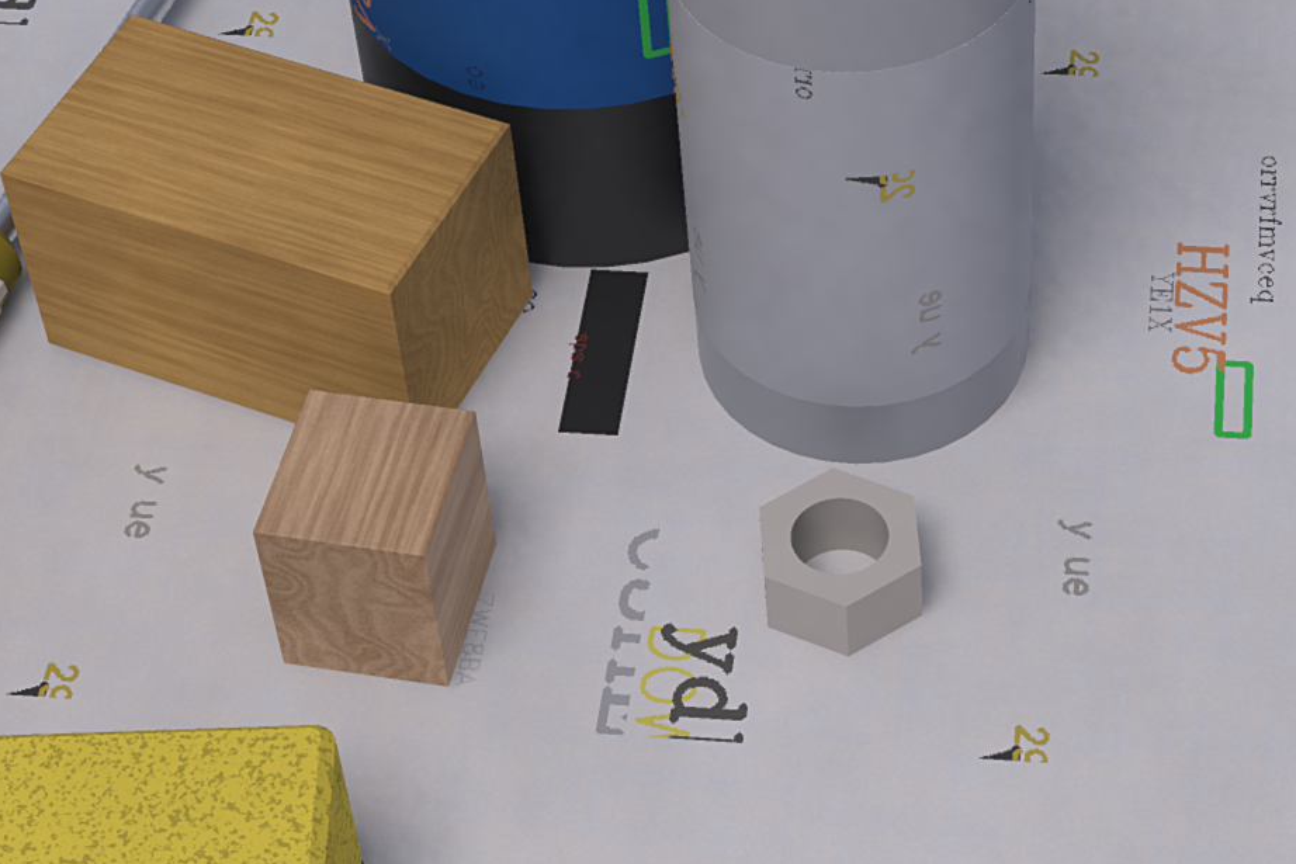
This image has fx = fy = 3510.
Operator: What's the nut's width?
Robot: I'd put it at 0.026 m.
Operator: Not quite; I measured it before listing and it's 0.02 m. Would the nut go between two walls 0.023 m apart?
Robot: Yes.
